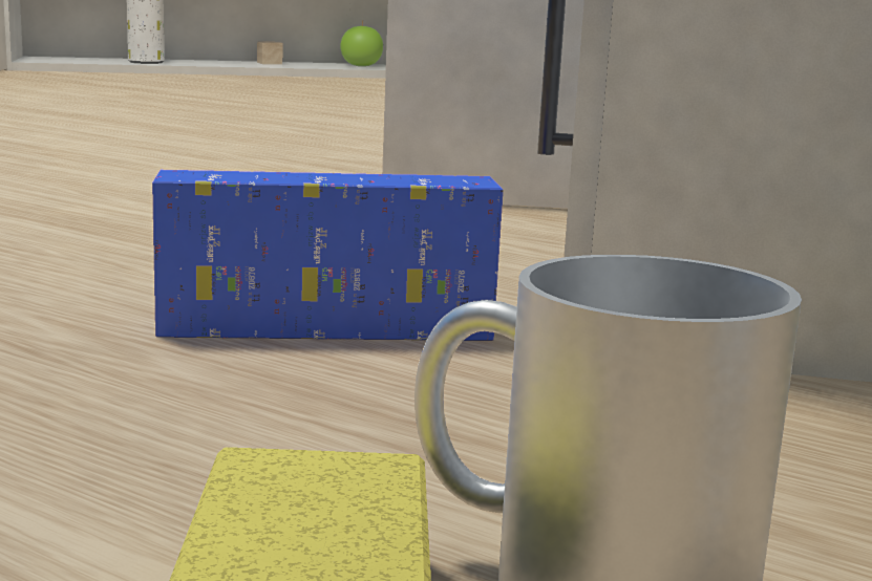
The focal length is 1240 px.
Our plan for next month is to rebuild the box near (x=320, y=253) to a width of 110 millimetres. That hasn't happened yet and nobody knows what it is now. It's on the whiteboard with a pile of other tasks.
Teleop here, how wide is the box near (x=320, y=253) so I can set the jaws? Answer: 87 millimetres
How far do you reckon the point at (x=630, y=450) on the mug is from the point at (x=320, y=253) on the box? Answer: 335 millimetres
